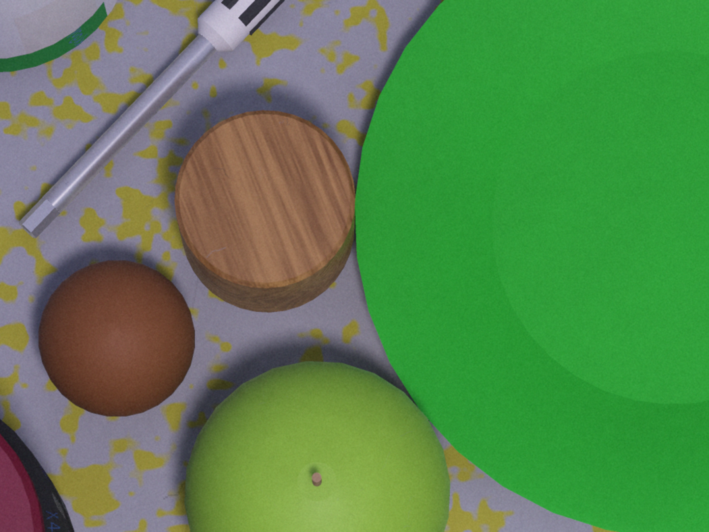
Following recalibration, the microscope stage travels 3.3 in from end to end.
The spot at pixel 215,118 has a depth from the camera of 43 in.
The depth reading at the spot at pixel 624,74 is 43 in.
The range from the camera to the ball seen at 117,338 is 40.9 in.
